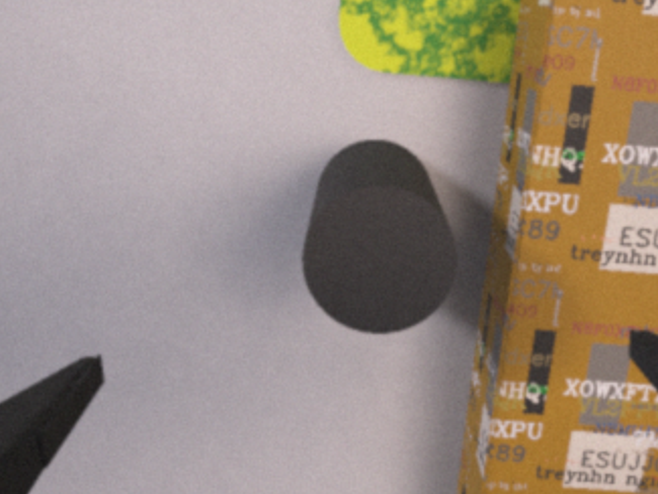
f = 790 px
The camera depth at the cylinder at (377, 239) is 16.5 cm.
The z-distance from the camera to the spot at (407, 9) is 20.5 cm.
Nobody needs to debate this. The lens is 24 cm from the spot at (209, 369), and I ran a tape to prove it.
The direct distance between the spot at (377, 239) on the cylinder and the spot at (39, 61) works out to 11.2 cm.
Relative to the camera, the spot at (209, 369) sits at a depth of 24 cm.
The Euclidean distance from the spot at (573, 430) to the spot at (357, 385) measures 6.6 cm.
